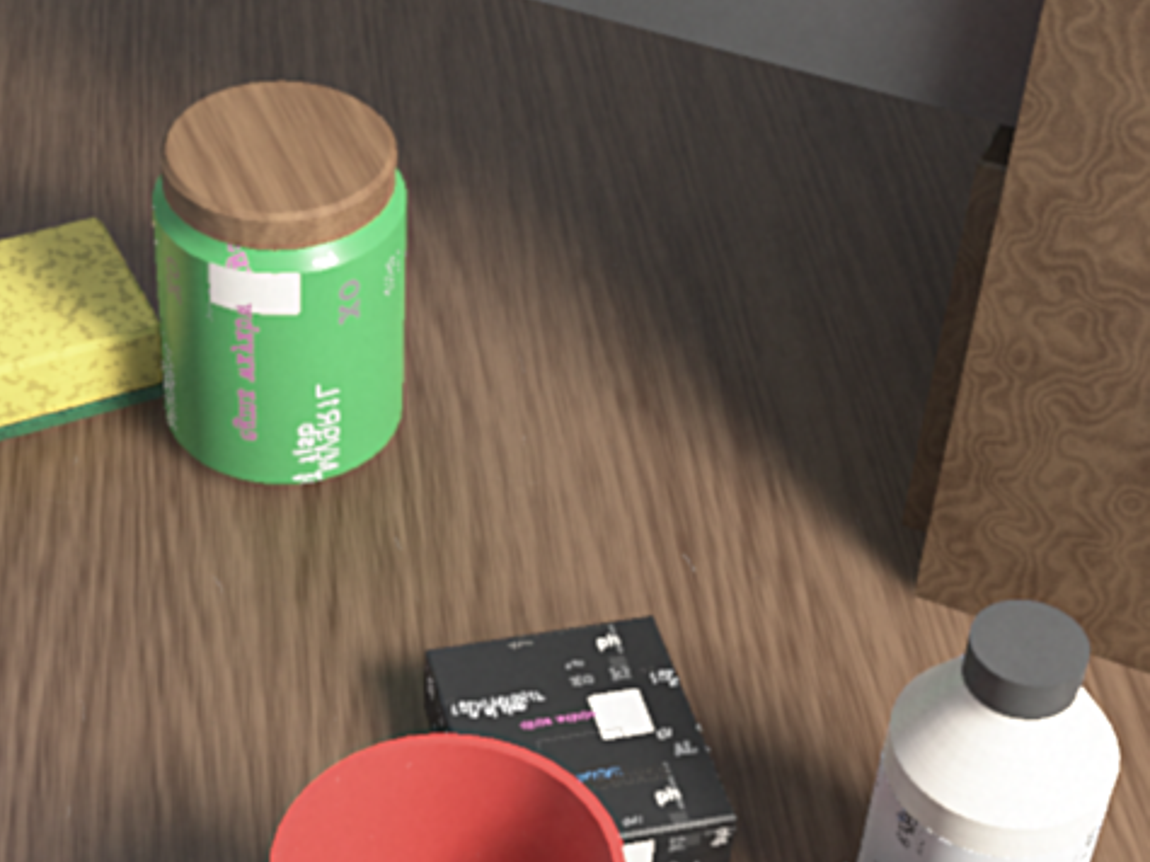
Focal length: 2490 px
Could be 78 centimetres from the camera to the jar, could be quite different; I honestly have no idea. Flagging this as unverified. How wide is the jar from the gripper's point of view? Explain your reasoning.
Distance ≈ 81.1 cm
Edges: (158, 283), (403, 283)
Size in pixels = 403 - 158 = 245 px
Physical size = distance * size in pixels / focal length = 81.1 * 245 / 2490 = 8.0 cm
